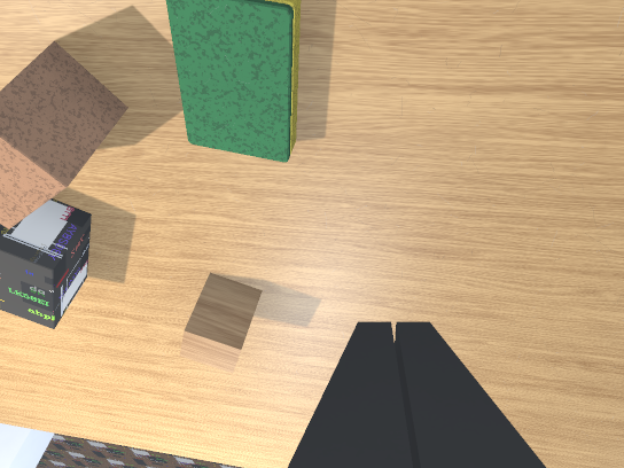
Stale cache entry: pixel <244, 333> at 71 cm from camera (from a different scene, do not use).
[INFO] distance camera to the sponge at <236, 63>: 32.6 cm
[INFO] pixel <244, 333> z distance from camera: 51.3 cm
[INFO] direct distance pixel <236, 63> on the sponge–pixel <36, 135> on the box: 13.4 cm
